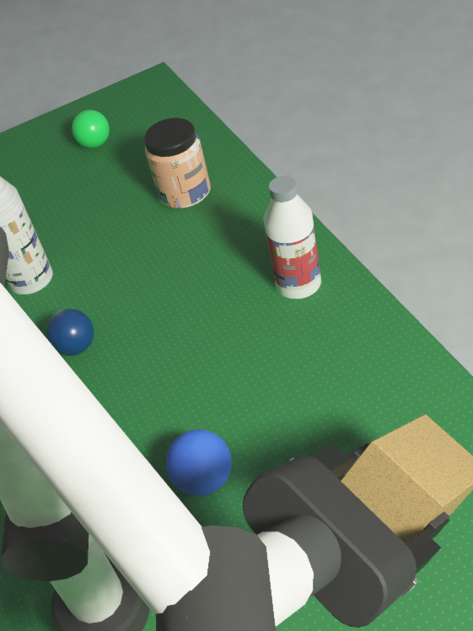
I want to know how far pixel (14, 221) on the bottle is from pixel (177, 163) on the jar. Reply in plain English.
It comes to 22.8cm.
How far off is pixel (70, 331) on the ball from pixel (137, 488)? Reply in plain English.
Just about 57.2cm.
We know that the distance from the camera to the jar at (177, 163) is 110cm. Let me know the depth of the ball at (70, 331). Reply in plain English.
97.5cm.
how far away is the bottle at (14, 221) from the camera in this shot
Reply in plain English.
The camera is 102.3cm from the bottle at (14, 221).
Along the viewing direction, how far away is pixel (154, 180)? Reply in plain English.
113.9cm from the camera.
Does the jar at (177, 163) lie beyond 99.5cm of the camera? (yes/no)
yes
